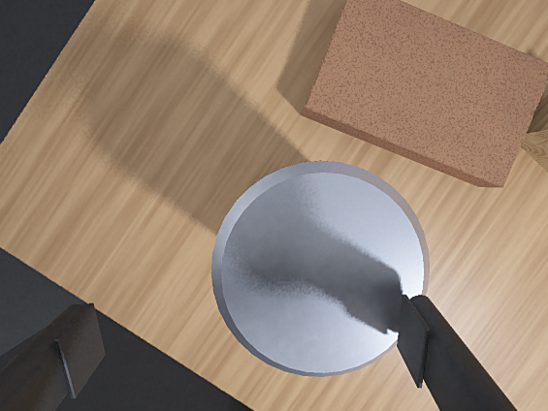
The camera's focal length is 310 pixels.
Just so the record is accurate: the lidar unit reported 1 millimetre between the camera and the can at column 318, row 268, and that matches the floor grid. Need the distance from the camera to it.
Roughly 100 millimetres. The 1 millimetre figure must have the wrong number or unit.
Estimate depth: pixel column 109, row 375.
The camera is 512 millimetres from pixel column 109, row 375.
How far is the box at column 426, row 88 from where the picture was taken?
The depth is 179 millimetres.
